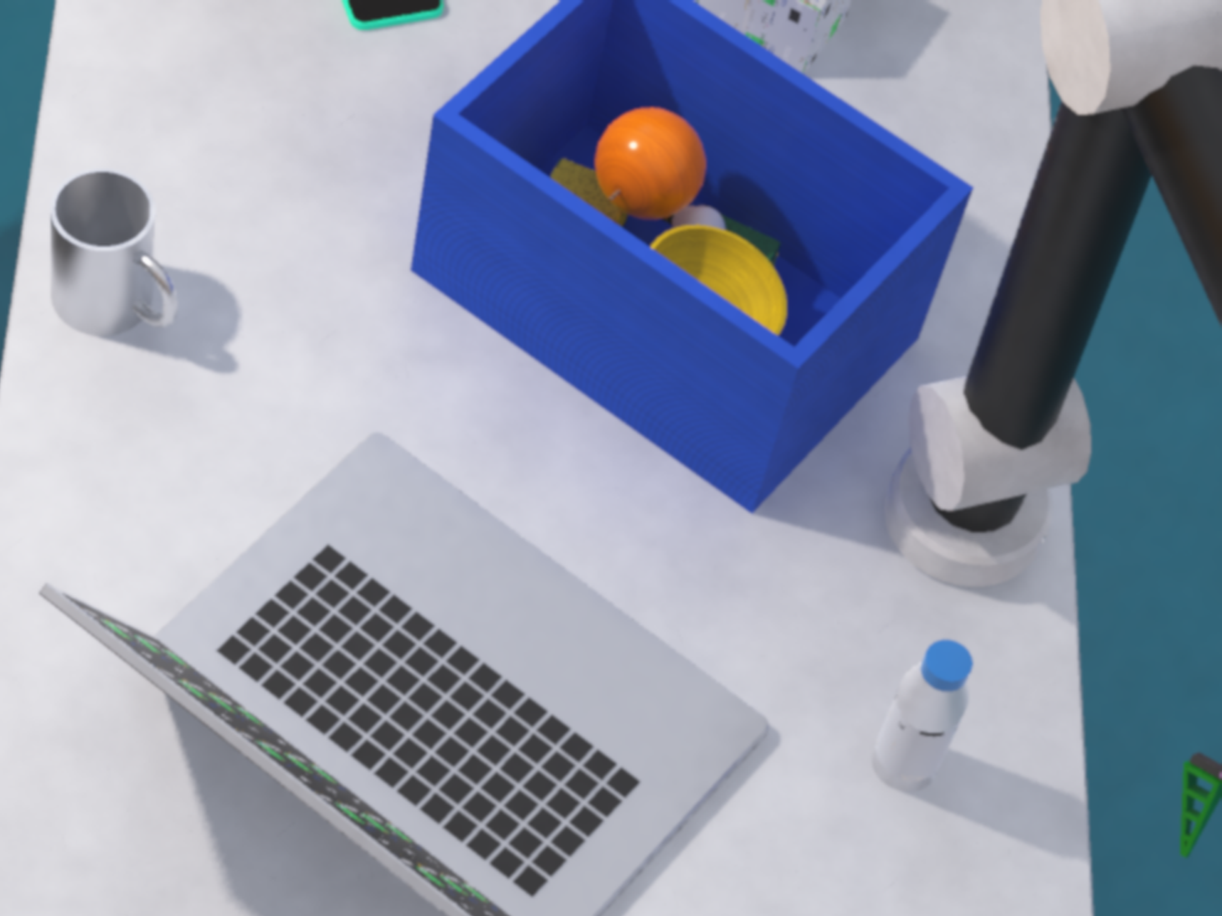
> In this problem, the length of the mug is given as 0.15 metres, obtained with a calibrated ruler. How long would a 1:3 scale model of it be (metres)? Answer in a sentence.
That would be 0.05 metres.
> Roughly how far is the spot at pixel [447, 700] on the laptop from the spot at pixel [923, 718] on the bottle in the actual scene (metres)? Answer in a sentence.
Measured point to point, the spot at pixel [447, 700] on the laptop and the spot at pixel [923, 718] on the bottle are 0.4 metres apart.
